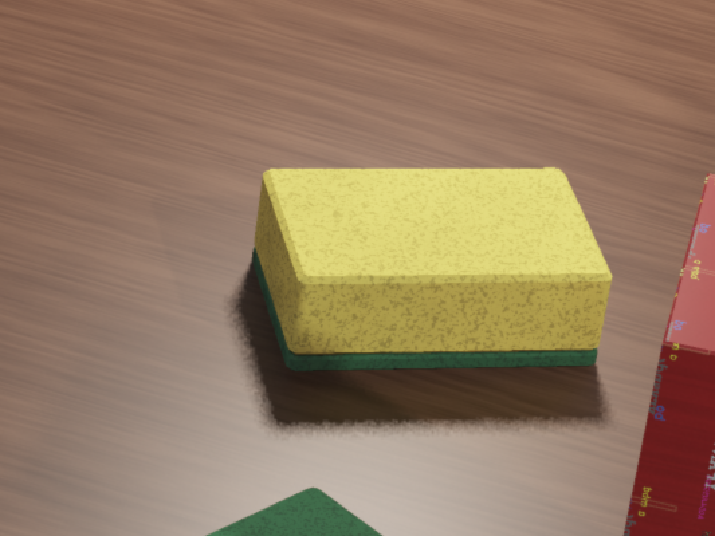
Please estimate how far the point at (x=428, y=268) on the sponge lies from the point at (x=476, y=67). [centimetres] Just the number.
21.2
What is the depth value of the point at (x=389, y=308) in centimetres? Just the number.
124.6
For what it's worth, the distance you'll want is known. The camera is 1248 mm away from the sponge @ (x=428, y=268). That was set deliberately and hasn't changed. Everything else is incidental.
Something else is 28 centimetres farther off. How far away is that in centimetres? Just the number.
152.8
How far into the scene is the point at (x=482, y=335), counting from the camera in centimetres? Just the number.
126.1
